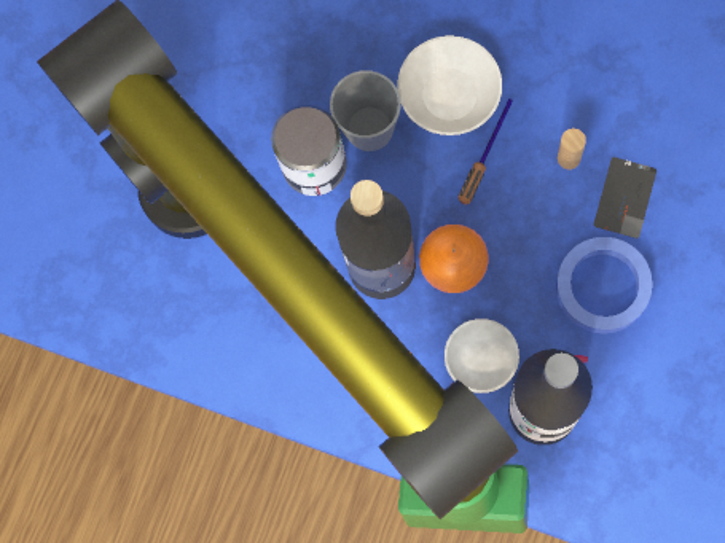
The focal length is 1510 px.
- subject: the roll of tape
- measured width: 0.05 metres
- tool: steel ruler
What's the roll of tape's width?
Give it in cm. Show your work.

Physical span = 5.0 cm (from the question)
Answer: 5.0 cm
